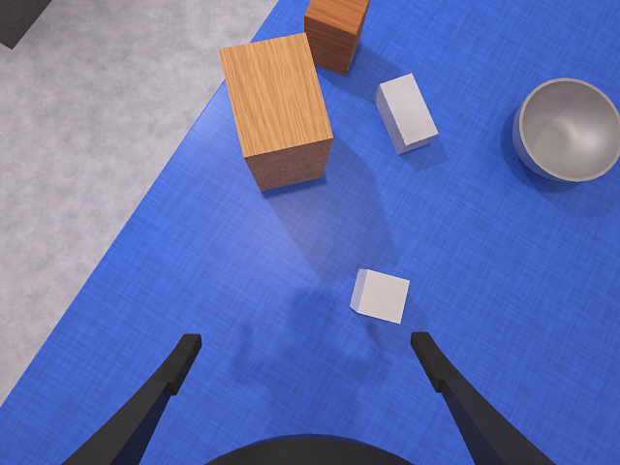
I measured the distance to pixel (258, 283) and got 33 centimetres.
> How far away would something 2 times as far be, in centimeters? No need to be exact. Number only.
66
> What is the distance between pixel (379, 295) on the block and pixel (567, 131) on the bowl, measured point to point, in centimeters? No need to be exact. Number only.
32
